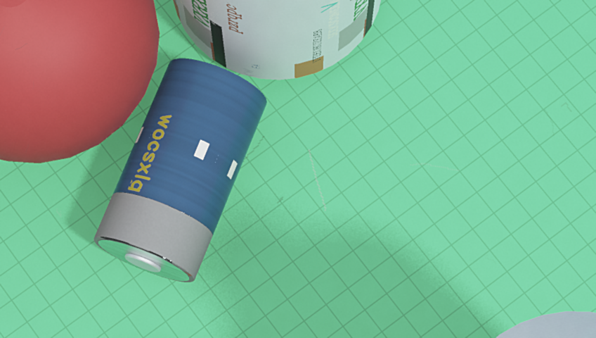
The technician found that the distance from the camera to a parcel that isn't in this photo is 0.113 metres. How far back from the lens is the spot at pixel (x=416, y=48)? 0.543 metres
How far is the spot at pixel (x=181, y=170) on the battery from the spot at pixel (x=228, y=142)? 0.017 metres
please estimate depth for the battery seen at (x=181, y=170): 0.497 metres
